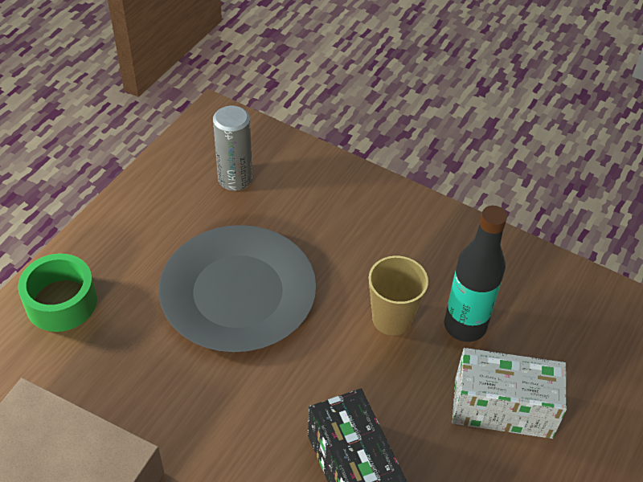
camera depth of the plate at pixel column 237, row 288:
131cm
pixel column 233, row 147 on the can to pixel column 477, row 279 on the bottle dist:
41.7cm
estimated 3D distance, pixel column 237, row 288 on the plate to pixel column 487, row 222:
38.7cm
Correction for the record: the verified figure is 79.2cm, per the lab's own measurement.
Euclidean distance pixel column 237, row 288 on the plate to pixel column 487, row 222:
79.2cm
